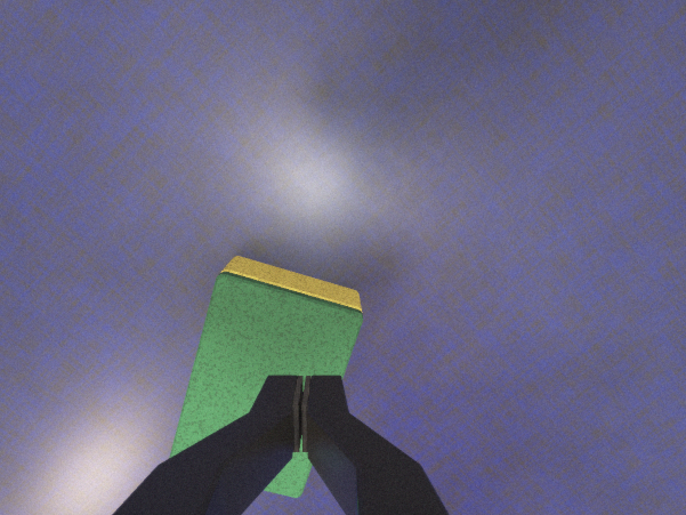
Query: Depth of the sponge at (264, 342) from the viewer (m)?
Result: Approx. 0.197 metres.
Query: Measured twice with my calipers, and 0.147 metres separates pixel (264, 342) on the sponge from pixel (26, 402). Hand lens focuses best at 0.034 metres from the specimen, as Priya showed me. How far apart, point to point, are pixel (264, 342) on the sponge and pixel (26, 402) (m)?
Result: 0.147 metres.
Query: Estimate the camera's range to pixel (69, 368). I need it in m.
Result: Approx. 0.234 metres.
